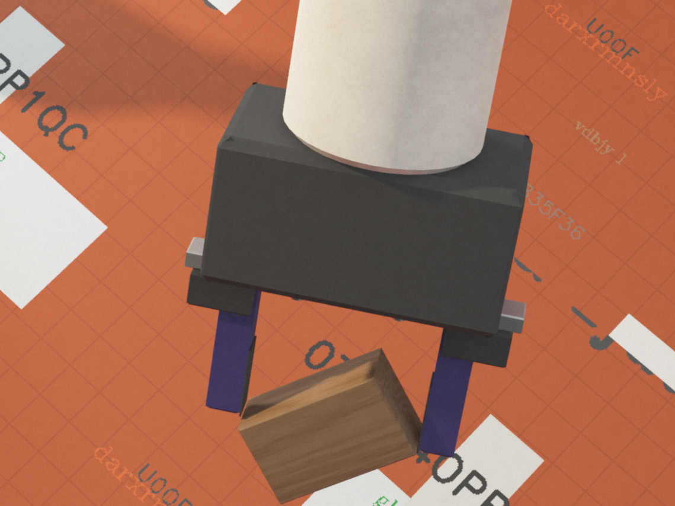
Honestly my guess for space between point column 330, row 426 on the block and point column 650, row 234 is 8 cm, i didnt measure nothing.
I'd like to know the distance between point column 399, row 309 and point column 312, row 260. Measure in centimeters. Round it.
Roughly 3 cm
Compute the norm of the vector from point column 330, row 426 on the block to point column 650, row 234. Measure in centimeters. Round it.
Roughly 31 cm
